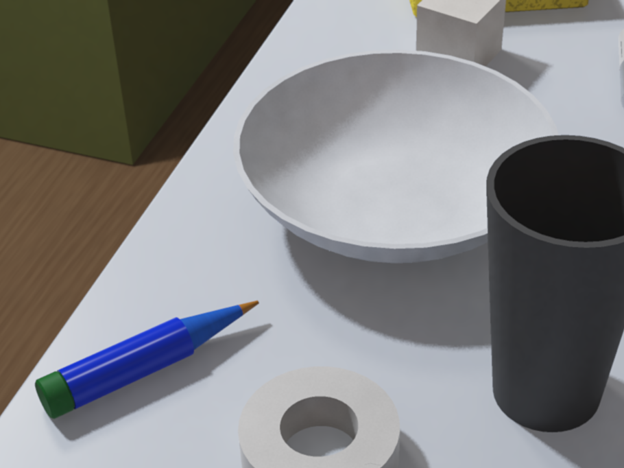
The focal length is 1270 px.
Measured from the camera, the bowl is 675 mm away.
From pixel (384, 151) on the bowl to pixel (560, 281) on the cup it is 226 mm.
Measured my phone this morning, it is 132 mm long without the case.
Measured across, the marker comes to 18 mm.
